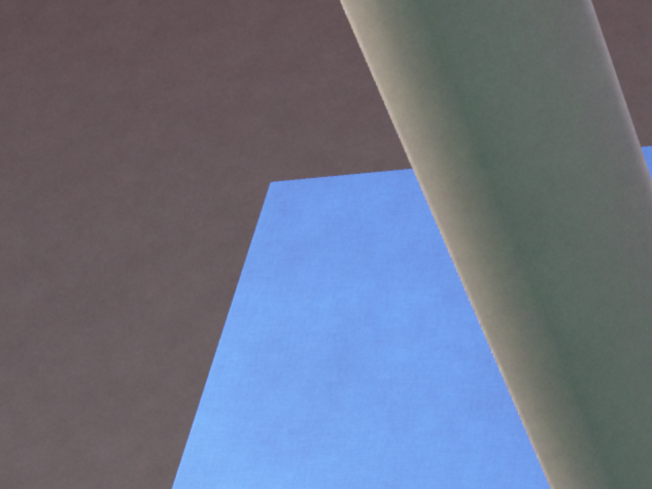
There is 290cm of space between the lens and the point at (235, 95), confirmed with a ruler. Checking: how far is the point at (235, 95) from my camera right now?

290cm.

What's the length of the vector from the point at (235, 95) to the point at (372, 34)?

249.4cm.

